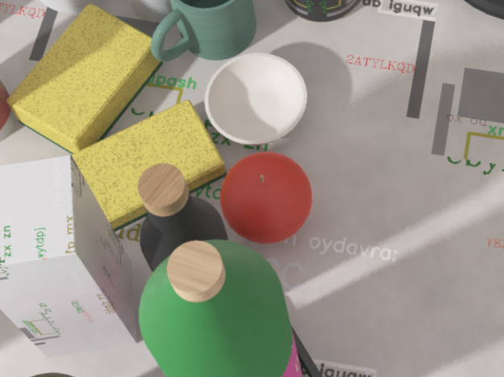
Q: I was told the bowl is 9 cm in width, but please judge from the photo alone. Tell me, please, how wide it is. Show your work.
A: Distance ~ 101.5 cm
Edge pixels: (205, 99), (306, 99)
Apparent size = 306 - 205 = 101 px
Focal length ~ 1180 px
Physical size = distance * apparent size / focal length = 101.5 * 101 / 1180 = 8.7 cm
